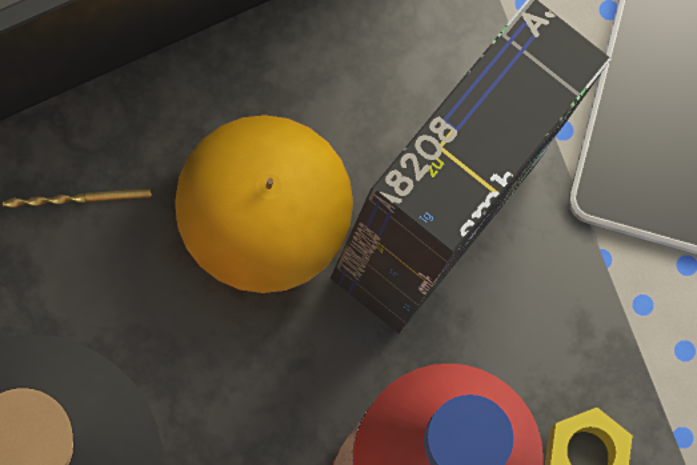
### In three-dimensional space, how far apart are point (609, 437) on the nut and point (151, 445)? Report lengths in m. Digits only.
0.299

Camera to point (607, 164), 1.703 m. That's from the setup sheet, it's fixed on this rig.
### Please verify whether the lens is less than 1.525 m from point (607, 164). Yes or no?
no

